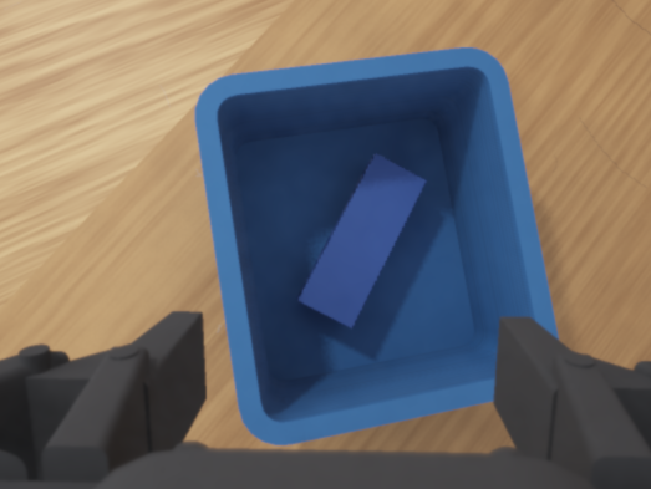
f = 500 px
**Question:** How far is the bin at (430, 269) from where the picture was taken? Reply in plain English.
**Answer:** The range from the camera to the bin at (430, 269) is 235 mm.

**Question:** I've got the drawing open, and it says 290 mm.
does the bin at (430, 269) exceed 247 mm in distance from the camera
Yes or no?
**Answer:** Yes

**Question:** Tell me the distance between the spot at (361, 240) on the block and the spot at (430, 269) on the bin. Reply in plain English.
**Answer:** Measured in 3D, the distance from the spot at (361, 240) on the block to the spot at (430, 269) on the bin is 54 mm.

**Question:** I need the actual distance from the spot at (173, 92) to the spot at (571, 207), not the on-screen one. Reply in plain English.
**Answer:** Going straight from the spot at (173, 92) to the spot at (571, 207) covers 247 mm.

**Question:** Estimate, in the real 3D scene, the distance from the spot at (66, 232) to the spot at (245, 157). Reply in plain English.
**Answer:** Between the spot at (66, 232) and the spot at (245, 157), the distance is 105 mm.

